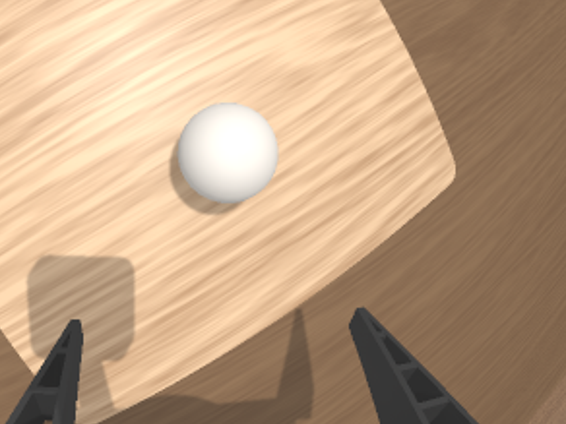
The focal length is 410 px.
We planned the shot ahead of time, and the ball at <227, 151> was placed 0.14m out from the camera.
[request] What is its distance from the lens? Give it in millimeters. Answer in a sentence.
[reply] The distance from the camera to the ball at <227, 151> is 140 mm.
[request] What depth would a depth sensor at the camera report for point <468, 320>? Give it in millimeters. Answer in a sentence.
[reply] The distance from the camera to point <468, 320> is 261 mm.
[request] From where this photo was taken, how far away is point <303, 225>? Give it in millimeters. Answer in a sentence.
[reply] The distance between the lens and point <303, 225> is 199 mm.
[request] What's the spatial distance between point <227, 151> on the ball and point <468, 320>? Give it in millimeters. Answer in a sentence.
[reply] The Euclidean distance from point <227, 151> on the ball to point <468, 320> measures 213 mm.
